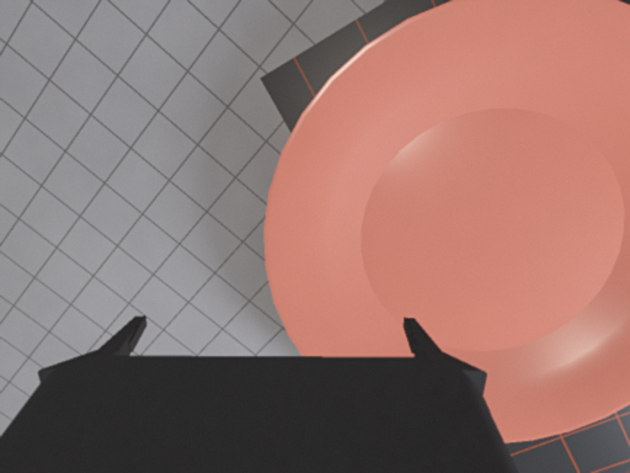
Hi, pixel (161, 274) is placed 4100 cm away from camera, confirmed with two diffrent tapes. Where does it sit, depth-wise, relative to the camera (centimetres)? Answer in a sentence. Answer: 4100 cm can't be right. It looks like about 30.8 cm.
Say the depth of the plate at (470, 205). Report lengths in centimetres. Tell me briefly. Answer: About 27.4 cm.
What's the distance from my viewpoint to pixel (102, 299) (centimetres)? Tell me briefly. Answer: 31.7 cm.
